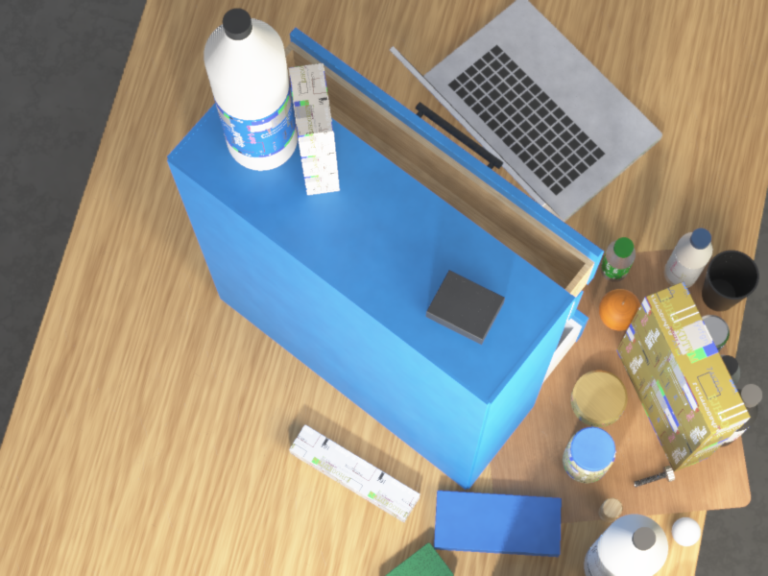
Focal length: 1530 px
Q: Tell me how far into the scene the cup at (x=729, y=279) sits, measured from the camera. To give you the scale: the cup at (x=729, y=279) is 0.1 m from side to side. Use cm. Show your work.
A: True span = 10.0 cm, as given
Endpoints: (704, 303), (750, 257)
Span in pixels = √((750 - 704)² + (303 - 257)²) = 65 px
Depth = focal length × true span / span in pixels = 1530 × 10.0 / 65 = 235.4 cm
